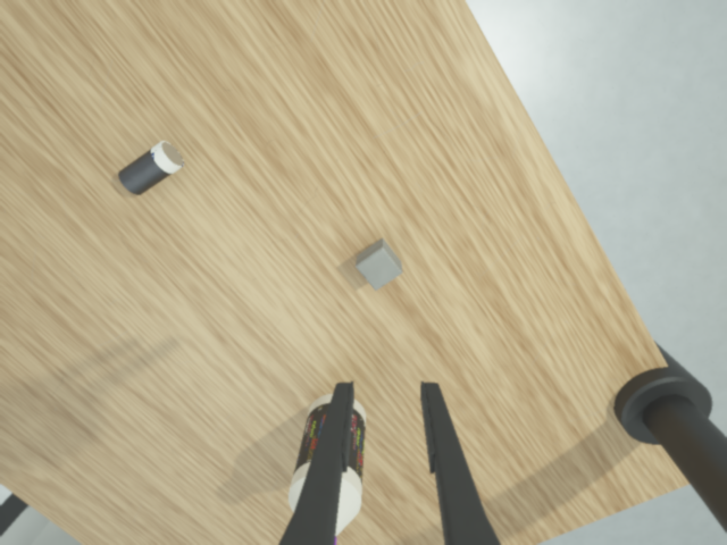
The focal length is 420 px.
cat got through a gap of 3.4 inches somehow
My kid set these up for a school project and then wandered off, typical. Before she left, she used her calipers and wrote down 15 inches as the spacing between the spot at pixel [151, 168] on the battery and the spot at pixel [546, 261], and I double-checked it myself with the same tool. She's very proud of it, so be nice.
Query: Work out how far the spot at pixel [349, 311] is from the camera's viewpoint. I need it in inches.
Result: 18 inches.
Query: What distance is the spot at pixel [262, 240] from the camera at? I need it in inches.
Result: The camera is 17 inches from the spot at pixel [262, 240].
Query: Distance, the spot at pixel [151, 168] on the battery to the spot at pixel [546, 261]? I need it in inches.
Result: Straight line: 15 inches.
